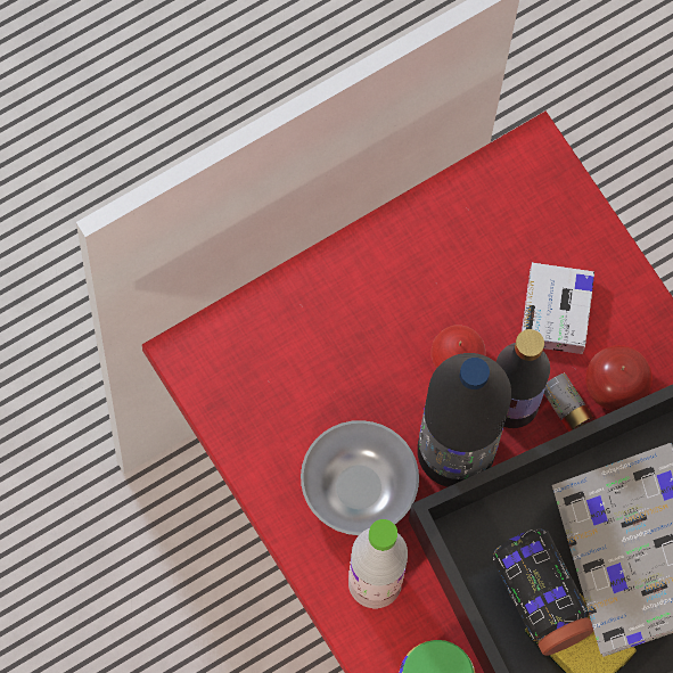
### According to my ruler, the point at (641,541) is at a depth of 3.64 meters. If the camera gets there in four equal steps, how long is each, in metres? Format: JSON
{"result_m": 0.91}

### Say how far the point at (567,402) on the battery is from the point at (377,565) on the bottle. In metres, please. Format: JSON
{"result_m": 0.37}

